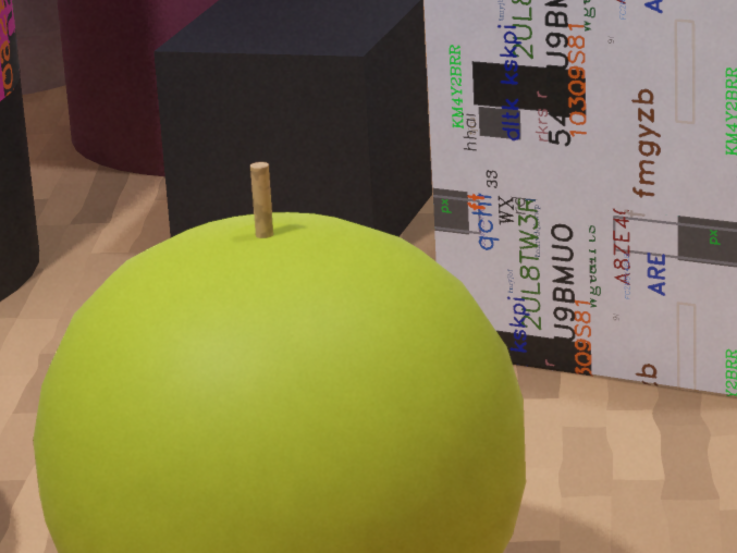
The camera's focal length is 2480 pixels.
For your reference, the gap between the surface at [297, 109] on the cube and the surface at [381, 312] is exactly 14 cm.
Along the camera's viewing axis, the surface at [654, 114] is 34 cm out.
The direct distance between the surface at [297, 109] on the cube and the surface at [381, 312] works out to 14 cm.
